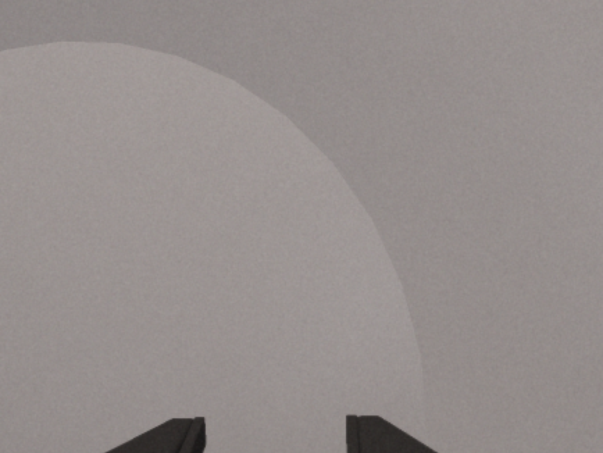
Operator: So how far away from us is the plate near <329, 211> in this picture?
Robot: 10.9 cm
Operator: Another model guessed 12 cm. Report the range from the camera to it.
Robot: 10.9 cm
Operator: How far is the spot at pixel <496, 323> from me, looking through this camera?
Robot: 9.6 cm
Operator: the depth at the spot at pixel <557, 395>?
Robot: 9 cm
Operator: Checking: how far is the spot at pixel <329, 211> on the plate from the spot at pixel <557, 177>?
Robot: 4 cm
